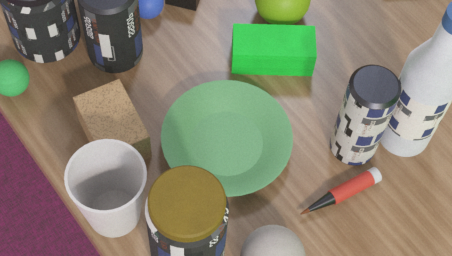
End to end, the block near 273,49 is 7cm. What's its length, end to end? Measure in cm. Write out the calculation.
Actual size = 7.0 cm (given)
No estimate is needed, so the answer is 7.0 cm.
